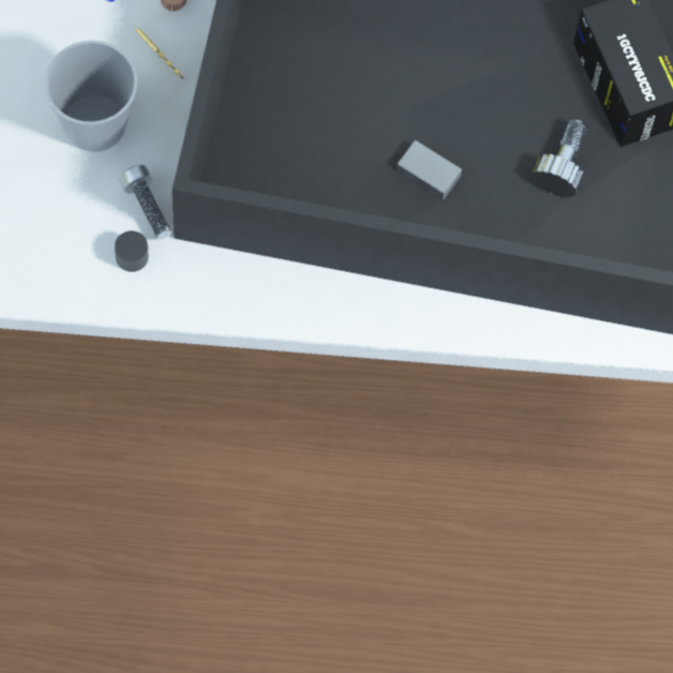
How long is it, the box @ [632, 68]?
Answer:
The overall length of the box @ [632, 68] works out to 14cm.
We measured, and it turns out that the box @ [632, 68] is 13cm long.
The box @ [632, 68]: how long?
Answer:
The span of the box @ [632, 68] along its longest direction is 13cm.
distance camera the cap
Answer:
In camera coordinates, the cap has a depth of 272cm.
